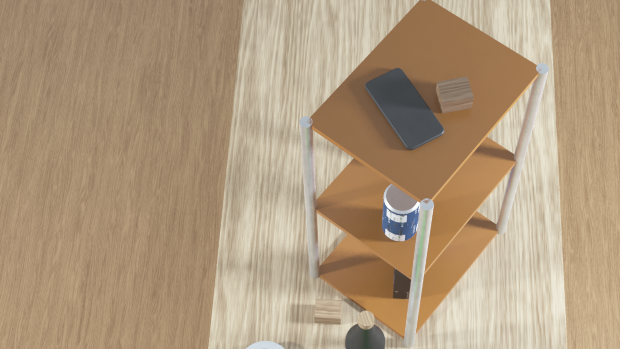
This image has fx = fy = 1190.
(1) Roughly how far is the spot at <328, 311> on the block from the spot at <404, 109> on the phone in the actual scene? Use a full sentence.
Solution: A string stretched from the spot at <328, 311> on the block to the spot at <404, 109> on the phone would measure 63 cm.
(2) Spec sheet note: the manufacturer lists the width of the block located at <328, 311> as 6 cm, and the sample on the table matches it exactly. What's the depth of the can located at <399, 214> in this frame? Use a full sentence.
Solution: The range from the camera to the can located at <399, 214> is 230 cm.
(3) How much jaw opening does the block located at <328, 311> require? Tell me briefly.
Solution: The block located at <328, 311> has a width of 6 cm.
